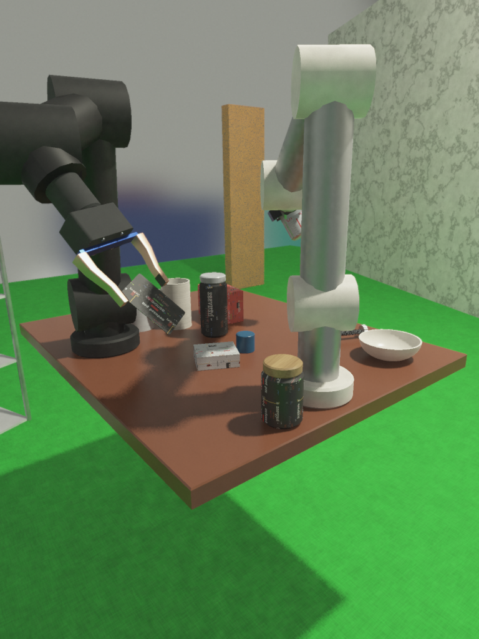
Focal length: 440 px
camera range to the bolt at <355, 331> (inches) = 38.3
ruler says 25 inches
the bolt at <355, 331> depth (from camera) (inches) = 25
